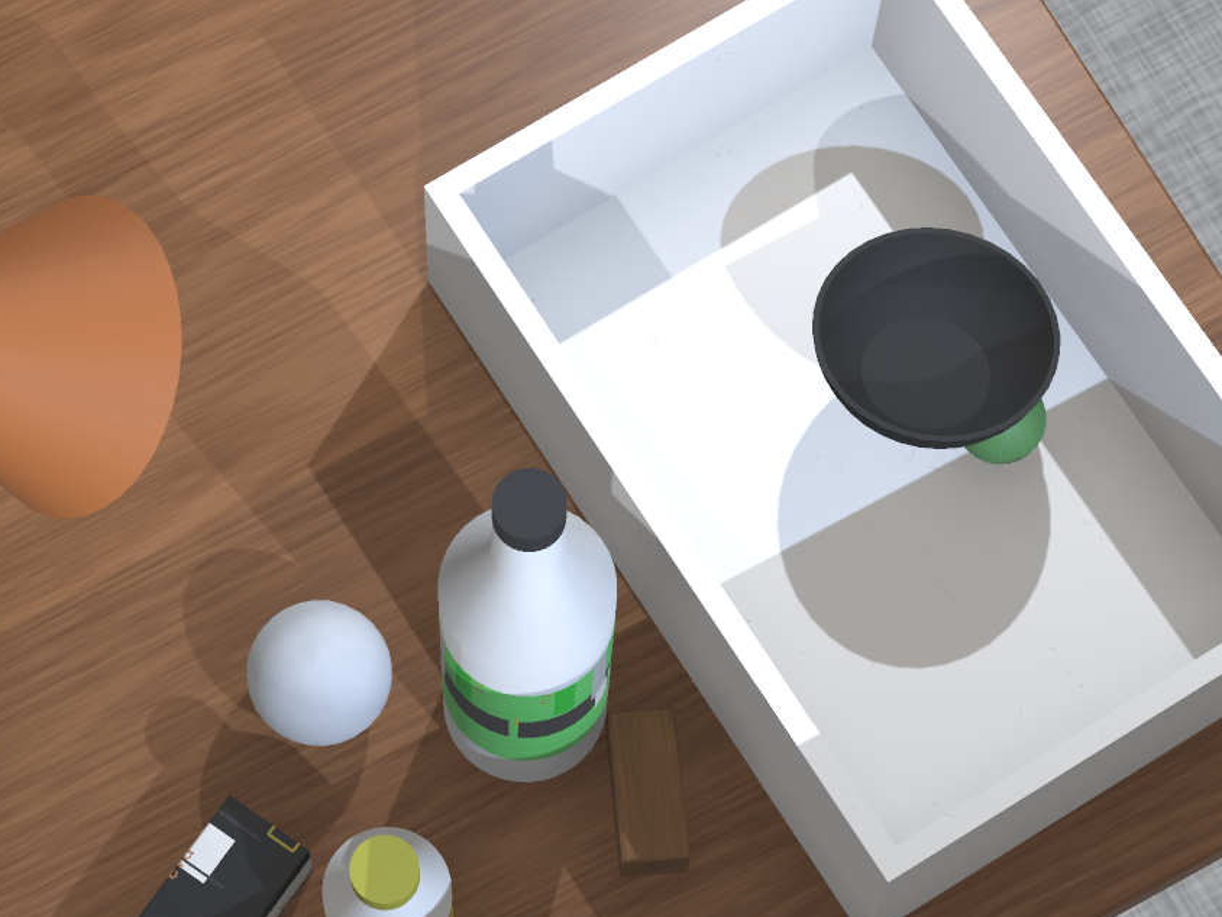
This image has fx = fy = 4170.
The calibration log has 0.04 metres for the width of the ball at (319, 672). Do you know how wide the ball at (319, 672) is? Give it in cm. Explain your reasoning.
Physical size = 4.0 cm (your figure)
No estimate is needed, so the answer is 4.0 cm.
